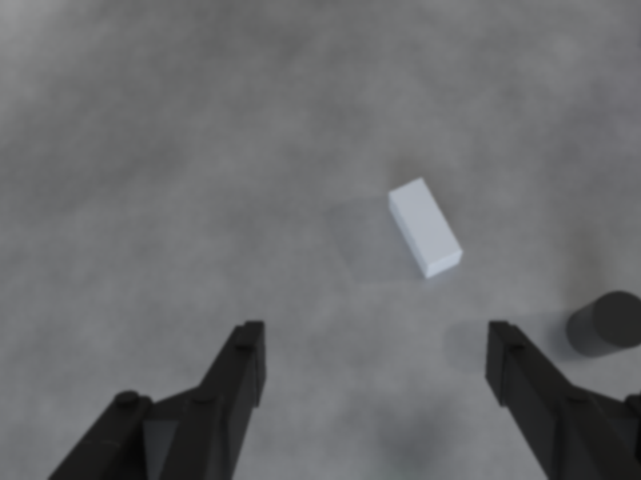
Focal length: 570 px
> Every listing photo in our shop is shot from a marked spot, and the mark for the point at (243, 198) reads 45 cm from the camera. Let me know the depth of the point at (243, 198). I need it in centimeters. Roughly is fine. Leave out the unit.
45
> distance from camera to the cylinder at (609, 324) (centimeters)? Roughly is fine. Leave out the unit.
33
